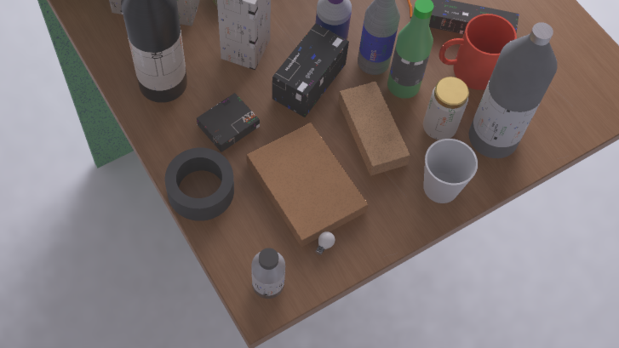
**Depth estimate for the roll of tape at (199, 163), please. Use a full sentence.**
Relative to the camera, the roll of tape at (199, 163) sits at a depth of 1.49 meters.

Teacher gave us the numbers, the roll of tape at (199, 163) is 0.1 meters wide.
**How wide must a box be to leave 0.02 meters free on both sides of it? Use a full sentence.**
That comes to 0.14 meters.

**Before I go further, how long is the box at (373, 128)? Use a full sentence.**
Along its longest axis, the box at (373, 128) measures 0.15 meters.

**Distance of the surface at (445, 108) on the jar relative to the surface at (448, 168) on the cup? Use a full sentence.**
Going straight from the surface at (448, 168) on the cup to the surface at (445, 108) on the jar covers 0.1 meters.

